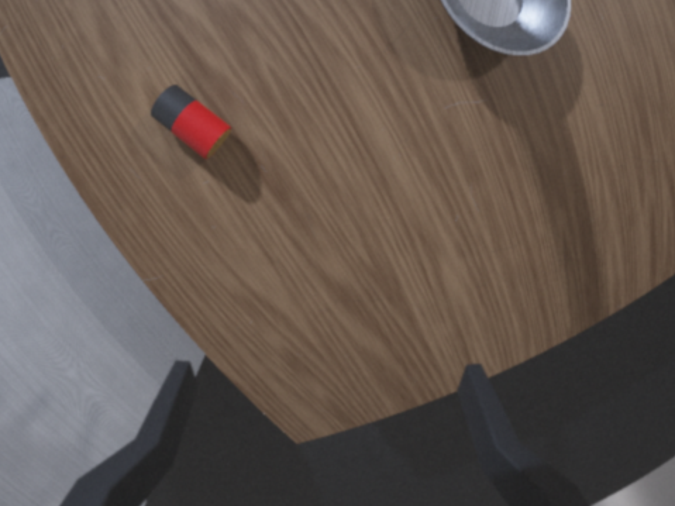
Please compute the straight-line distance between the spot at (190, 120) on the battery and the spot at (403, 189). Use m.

0.182 meters

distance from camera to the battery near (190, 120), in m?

0.24 meters

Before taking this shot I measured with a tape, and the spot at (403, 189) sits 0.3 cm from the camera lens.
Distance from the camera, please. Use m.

That 0.3 cm doesn't fit this picture. I'd estimate 0.296 meters.

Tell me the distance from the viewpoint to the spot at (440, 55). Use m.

0.245 meters

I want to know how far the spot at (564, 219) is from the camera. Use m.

0.303 meters

